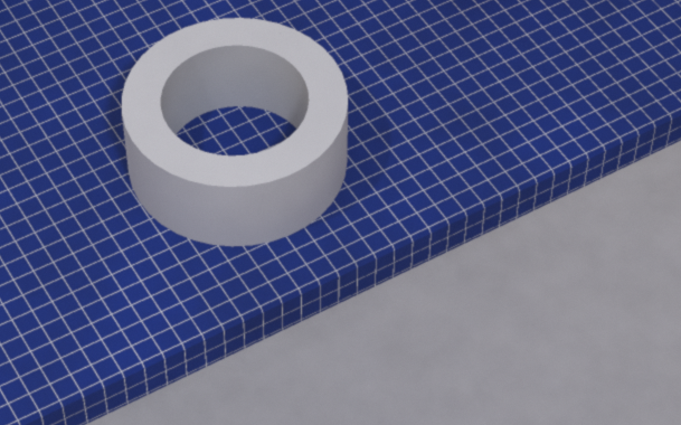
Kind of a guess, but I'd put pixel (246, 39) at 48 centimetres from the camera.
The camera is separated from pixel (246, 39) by 103.7 centimetres.
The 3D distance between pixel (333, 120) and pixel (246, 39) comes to 7.2 centimetres.
